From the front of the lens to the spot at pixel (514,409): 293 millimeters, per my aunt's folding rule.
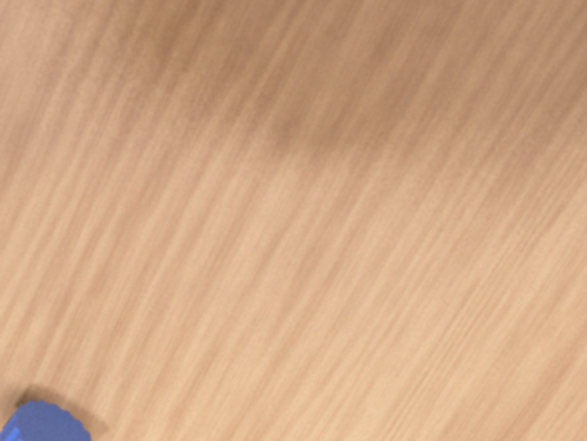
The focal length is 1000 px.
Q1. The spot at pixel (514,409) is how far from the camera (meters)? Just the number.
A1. 0.293

